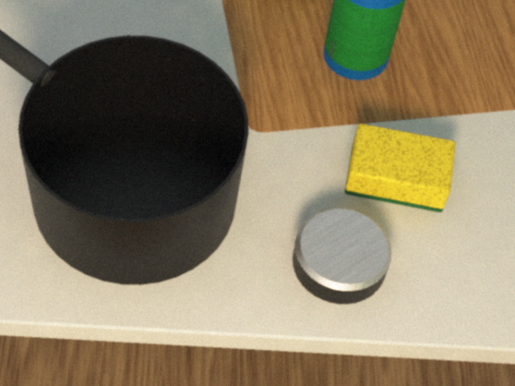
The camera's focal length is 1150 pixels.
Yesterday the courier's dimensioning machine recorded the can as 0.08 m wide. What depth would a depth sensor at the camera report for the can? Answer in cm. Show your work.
Real size ≈ 8.0 cm (your figure)
Endpoints: (296, 240), (387, 271)
Size in pixels = √((387 - 296)² + (271 - 240)²) = 96 px
Distance from the camera = focal length × real size / size in pixels = 1150 × 8.0 / 96 = 95.8 cm
